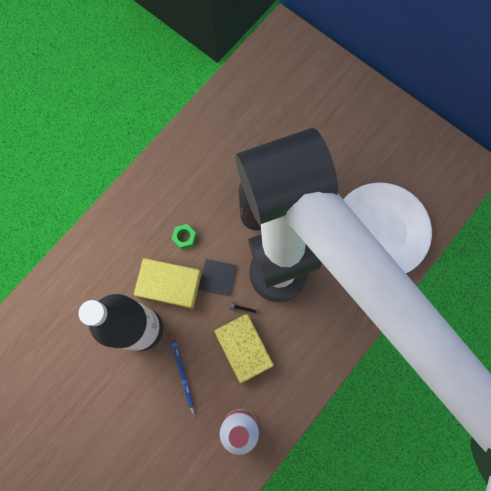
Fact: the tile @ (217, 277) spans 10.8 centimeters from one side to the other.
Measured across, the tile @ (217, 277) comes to 10.8 centimeters.
